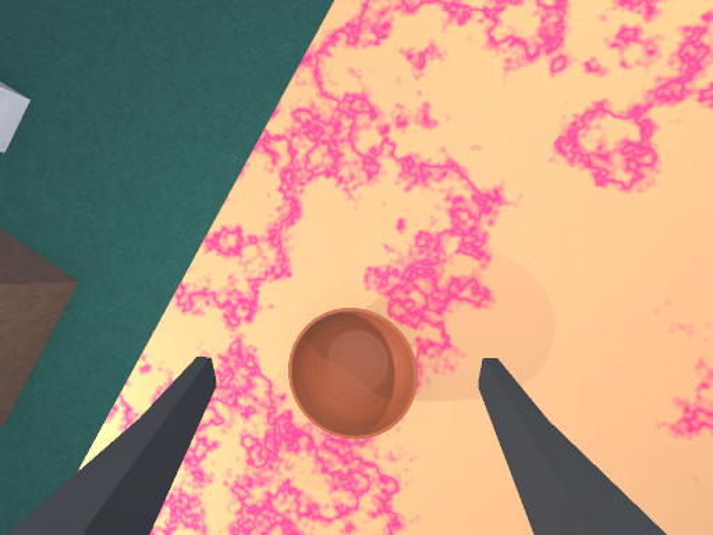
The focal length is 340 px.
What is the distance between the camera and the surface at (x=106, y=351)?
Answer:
About 113.7 centimetres.
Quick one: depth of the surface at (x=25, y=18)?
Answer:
About 118.9 centimetres.
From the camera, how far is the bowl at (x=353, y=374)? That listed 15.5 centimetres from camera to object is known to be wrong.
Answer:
About 33.1 centimetres.
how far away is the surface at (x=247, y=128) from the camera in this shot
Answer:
About 106.5 centimetres.
